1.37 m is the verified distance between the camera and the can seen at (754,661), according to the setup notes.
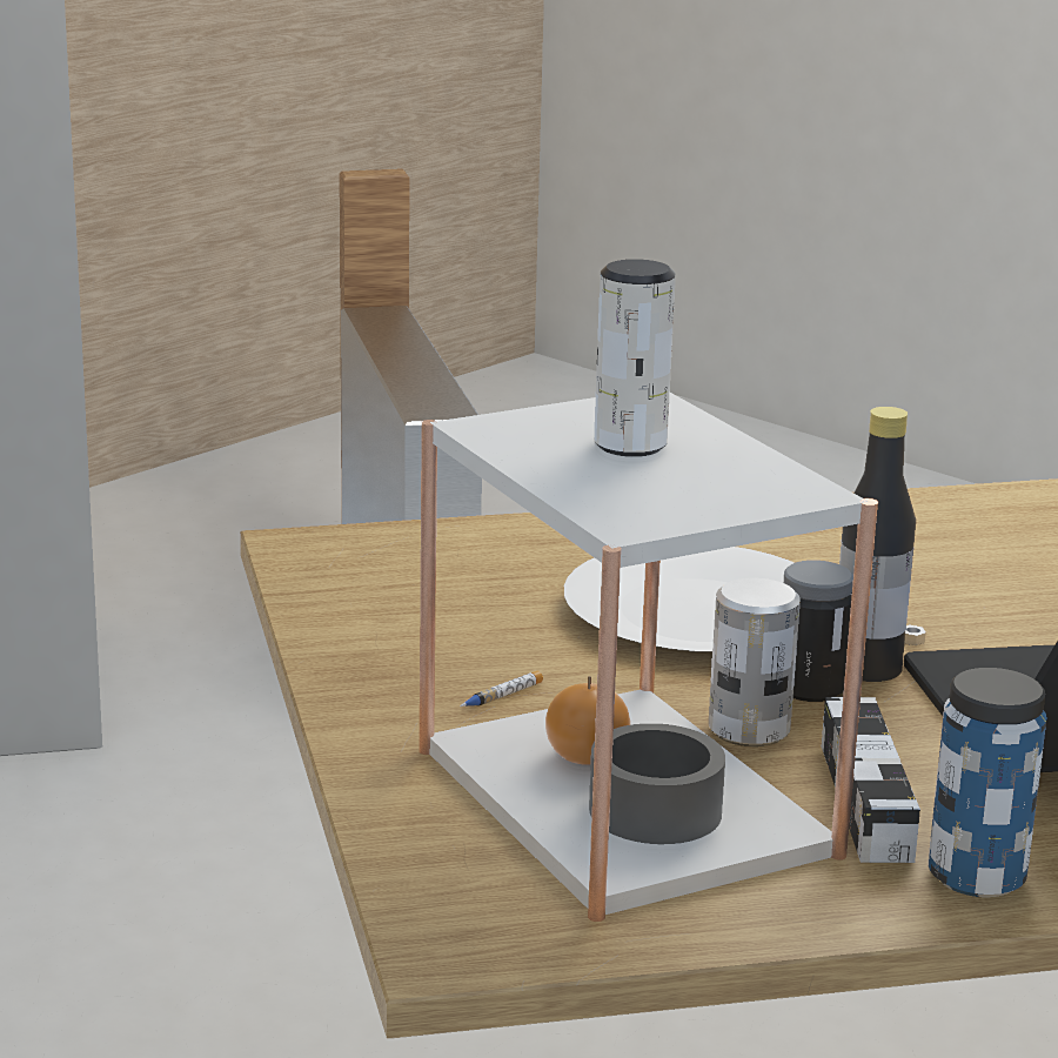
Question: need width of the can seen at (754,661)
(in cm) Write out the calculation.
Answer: Distance = 137.0 cm (your figure)
Opposite edges: (712, 659), (795, 665)
Size in the image = sqrt((795 - 712)**2 + (665 - 659)**2) = 83 px
Focal length ~ 2260 px
True size = distance * size in the image / focal length = 137.0 * 83 / 2260 = 5.0 cm
